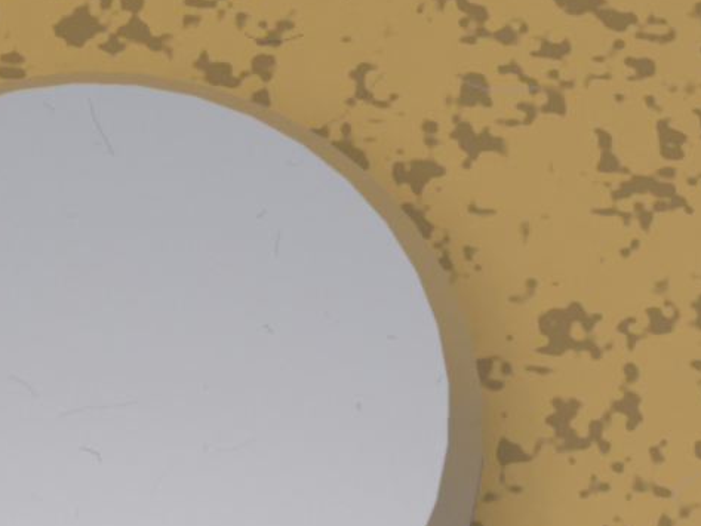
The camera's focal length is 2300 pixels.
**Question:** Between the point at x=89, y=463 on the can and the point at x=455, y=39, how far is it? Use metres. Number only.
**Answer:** 0.092

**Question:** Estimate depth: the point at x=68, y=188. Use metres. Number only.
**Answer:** 0.251

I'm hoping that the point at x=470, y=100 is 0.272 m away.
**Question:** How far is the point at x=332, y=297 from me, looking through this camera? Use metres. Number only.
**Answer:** 0.247

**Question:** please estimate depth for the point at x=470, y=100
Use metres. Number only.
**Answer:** 0.299

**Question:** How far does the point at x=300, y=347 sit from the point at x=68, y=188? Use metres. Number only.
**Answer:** 0.032

